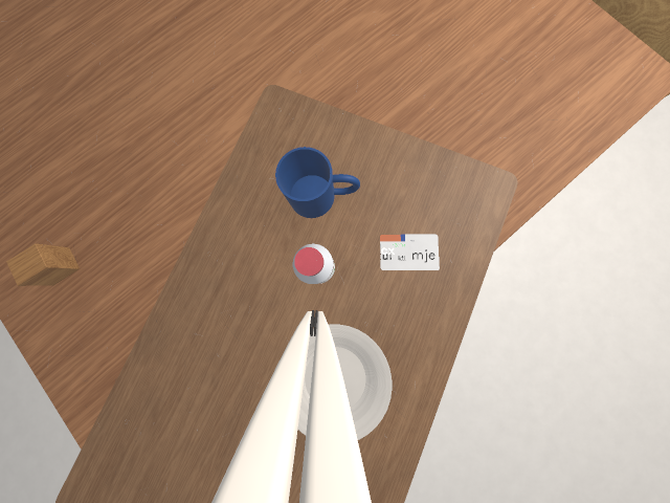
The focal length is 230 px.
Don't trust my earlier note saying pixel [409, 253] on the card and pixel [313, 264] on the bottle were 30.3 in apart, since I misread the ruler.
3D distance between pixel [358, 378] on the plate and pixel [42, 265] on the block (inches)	18.3
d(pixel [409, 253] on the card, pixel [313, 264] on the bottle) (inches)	6.7
